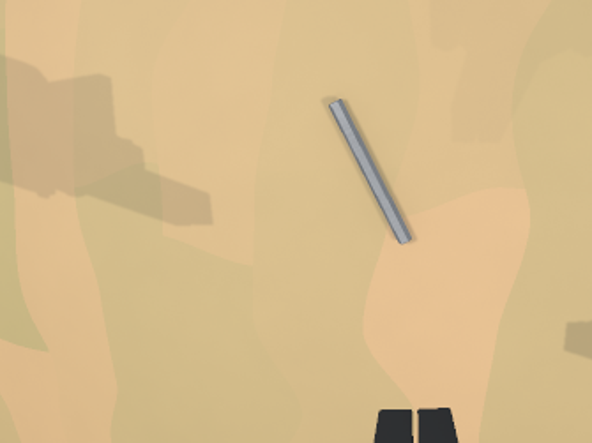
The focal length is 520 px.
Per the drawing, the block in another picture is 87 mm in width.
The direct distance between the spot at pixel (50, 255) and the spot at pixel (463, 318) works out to 180 mm.
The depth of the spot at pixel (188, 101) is 184 mm.
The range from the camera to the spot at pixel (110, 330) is 221 mm.
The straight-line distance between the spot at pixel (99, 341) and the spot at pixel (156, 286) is 47 mm.
